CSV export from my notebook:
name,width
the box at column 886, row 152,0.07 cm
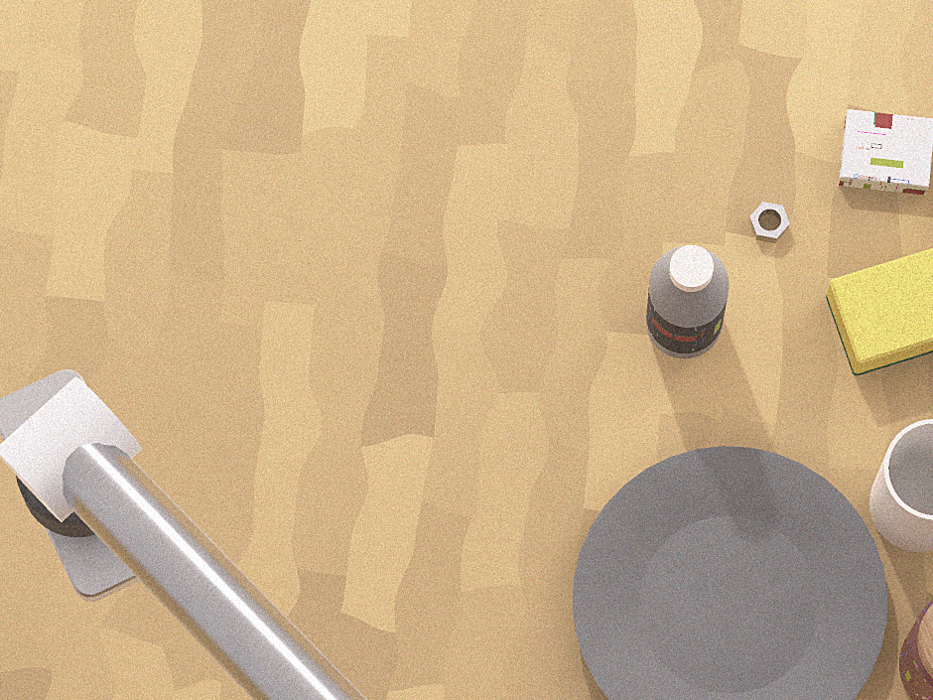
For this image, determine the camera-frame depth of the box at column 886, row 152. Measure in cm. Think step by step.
0.07 cm can't be right, so I'll go by the picture.
Physical span ≈ 6.6 cm
Opposite edges: (842, 147), (931, 157)
Apparent span = √((931 - 842)² + (157 - 147)²) = 90 px
Focal length ≈ 3310 px
Depth = focal length · physical span / apparent span = 3310 · 6.6 / 90 = 242.7 cm
